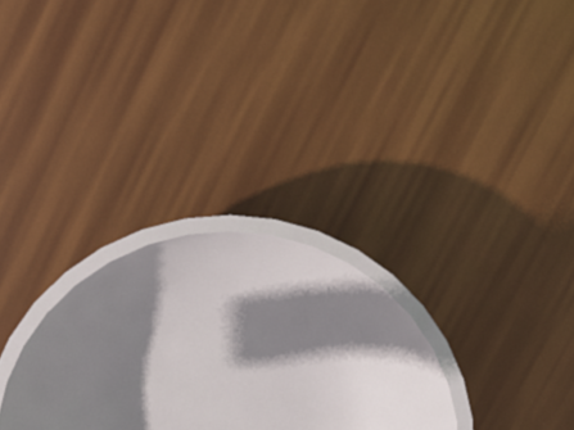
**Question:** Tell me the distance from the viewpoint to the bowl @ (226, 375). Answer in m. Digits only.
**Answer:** 0.18

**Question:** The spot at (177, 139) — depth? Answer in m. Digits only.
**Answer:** 0.175

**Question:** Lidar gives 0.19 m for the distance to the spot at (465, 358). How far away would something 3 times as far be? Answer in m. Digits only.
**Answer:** 0.57

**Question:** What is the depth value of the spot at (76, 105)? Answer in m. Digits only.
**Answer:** 0.174

